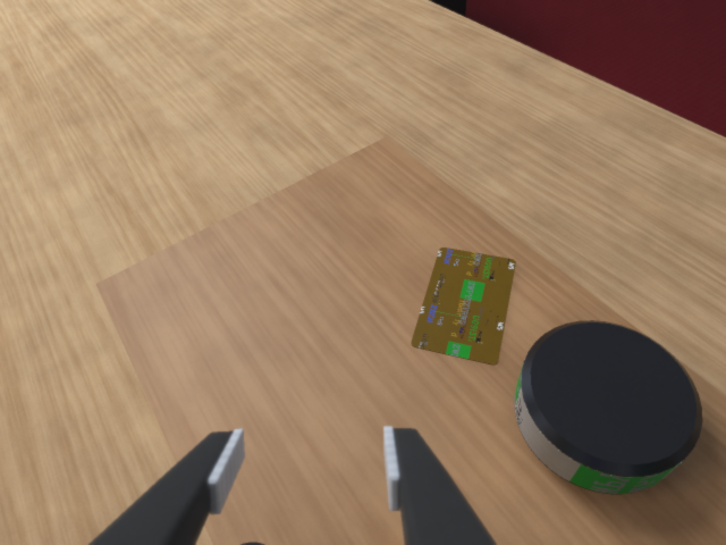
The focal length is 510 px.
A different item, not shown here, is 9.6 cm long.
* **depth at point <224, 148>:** 47.5 cm
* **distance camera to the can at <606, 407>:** 25 cm
